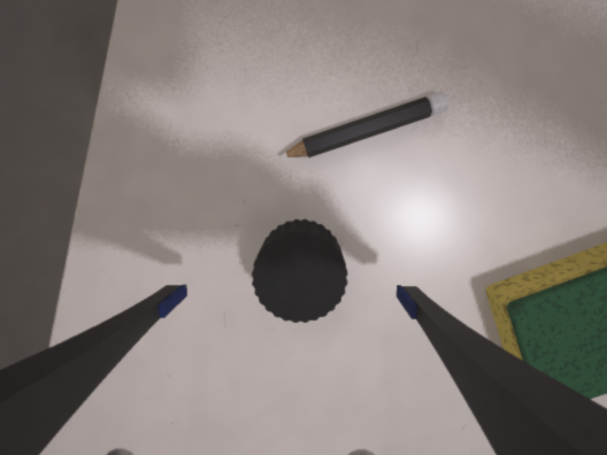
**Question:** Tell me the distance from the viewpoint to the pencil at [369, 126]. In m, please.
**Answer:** 0.172

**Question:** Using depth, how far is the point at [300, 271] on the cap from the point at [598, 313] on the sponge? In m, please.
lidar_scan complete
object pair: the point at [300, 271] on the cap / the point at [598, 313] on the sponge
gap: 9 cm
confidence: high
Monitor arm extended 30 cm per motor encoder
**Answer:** 0.09

